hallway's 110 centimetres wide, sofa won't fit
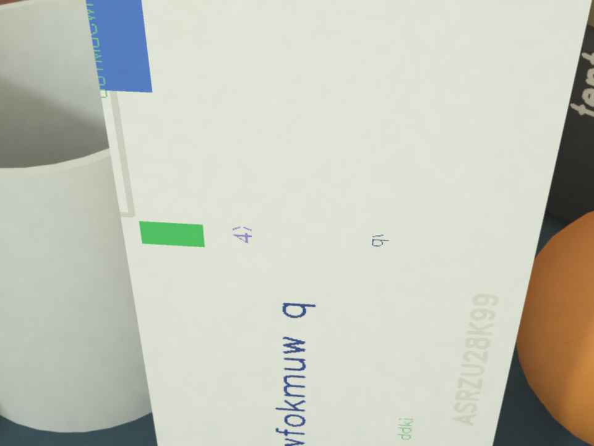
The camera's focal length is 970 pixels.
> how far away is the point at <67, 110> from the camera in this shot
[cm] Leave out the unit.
31.5
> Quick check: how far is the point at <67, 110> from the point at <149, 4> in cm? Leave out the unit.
17.6
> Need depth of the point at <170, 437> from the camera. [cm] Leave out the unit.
22.1
